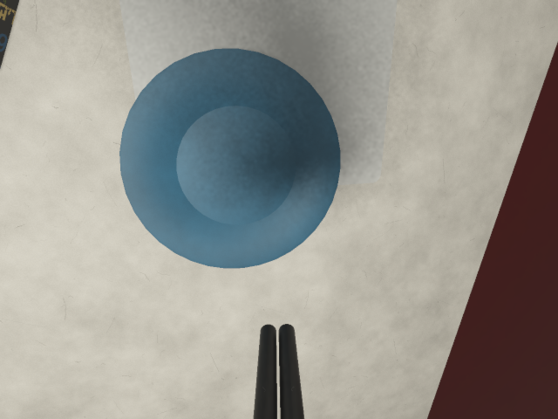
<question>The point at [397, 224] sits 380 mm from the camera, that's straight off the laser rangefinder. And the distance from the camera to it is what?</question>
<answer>380 mm</answer>
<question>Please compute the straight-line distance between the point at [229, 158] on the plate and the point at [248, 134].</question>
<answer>32 mm</answer>
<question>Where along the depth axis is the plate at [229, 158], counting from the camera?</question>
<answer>294 mm</answer>
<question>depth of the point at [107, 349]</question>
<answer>332 mm</answer>
